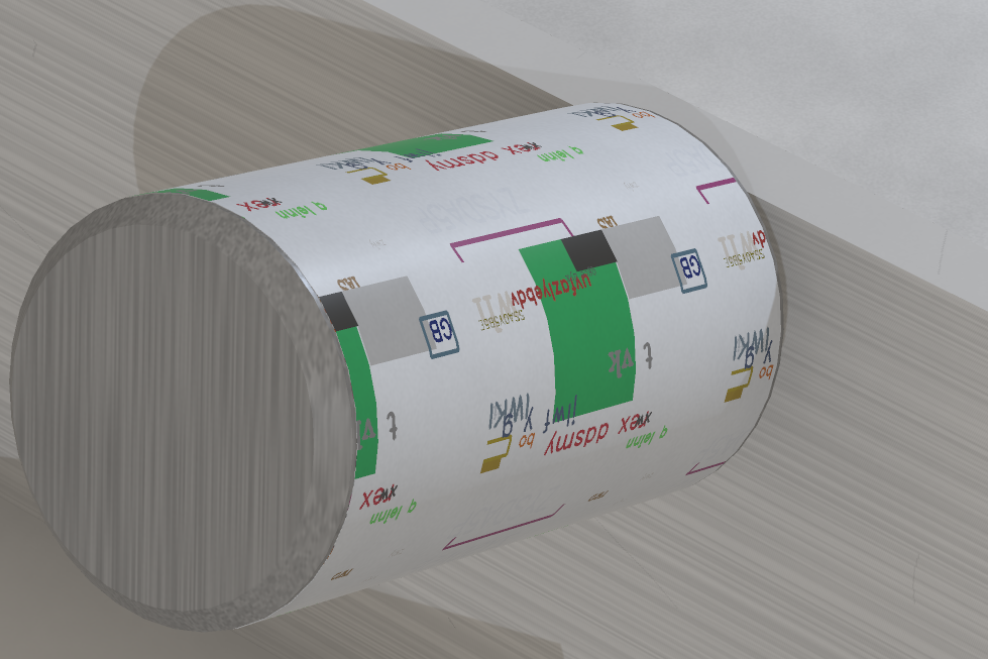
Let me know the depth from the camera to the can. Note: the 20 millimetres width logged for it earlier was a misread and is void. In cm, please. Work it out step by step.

Physical span ≈ 6.5 cm
Edges: (354, 151), (439, 564)
Apparent span = sqrt((439 - 354)^2 + (564 - 151)^2) = 422 px
Focal length ≈ 5410 px
Depth = focal length * physical span / apparent span = 5410 * 6.5 / 422 = 83.3 cm
